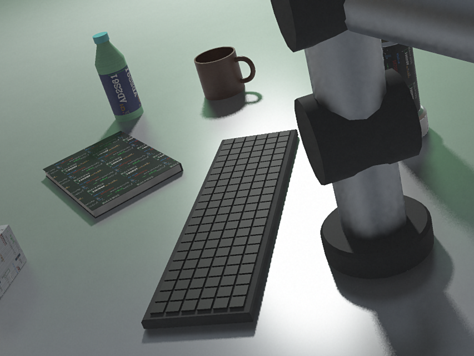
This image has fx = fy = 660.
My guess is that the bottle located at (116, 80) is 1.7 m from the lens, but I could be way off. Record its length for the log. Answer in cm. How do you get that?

Depth ≈ 128.9 cm
Endpoints: (99, 32), (130, 119)
Size in pixels = √((130 - 99)² + (119 - 32)²) = 92 px
True size = depth · size in pixels / focal length = 128.9 · 92 / 660 = 18.0 cm
